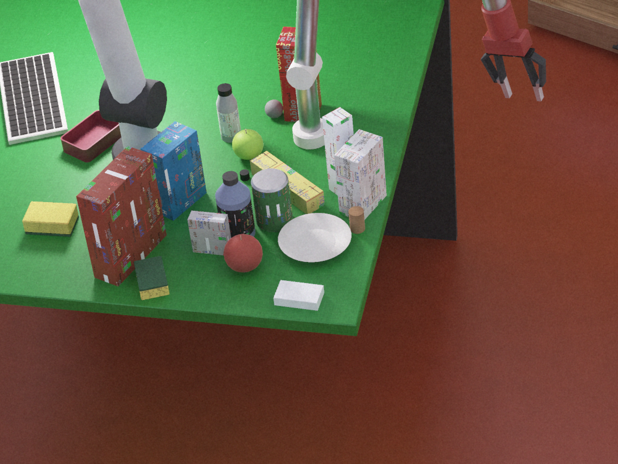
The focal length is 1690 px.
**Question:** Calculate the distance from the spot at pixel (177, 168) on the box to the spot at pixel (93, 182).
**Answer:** about 0.22 metres

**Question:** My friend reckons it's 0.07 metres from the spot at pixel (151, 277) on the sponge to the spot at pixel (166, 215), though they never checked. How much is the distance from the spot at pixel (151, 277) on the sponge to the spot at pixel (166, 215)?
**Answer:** about 0.21 metres

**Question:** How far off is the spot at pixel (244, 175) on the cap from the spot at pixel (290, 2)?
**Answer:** about 0.65 metres

